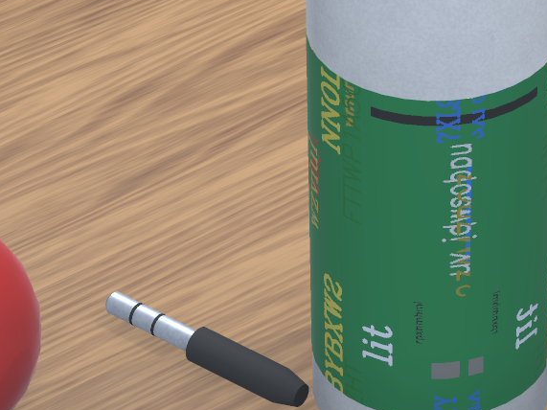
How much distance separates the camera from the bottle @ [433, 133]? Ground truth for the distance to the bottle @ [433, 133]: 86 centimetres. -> 86 centimetres
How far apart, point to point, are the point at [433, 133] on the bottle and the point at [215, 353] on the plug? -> roughly 11 centimetres
